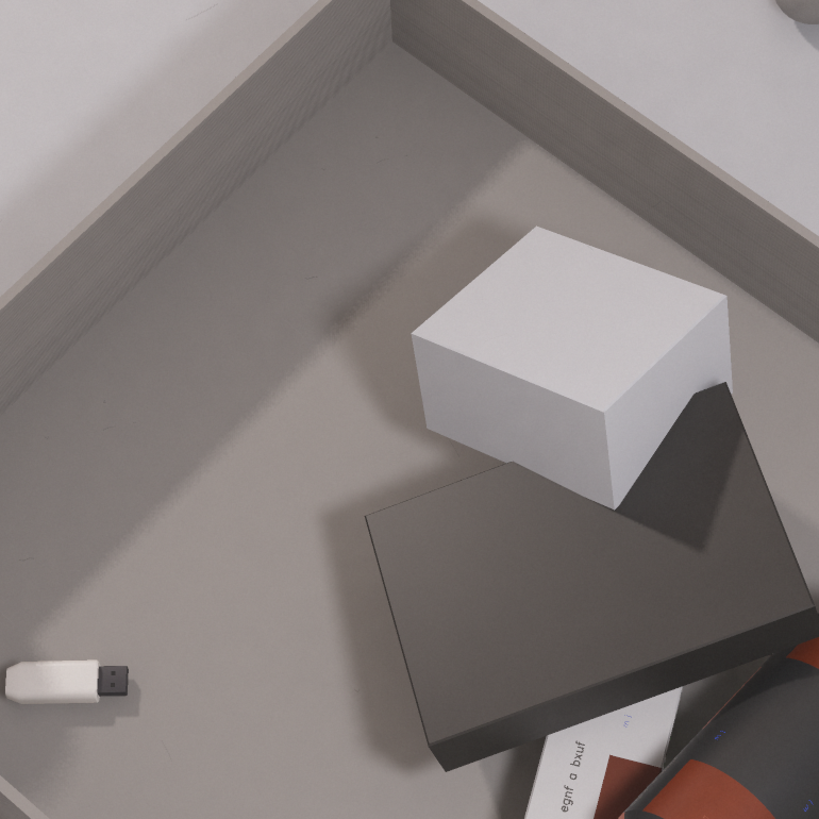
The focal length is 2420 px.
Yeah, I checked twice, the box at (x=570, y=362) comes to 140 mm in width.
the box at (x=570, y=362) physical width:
140 mm.
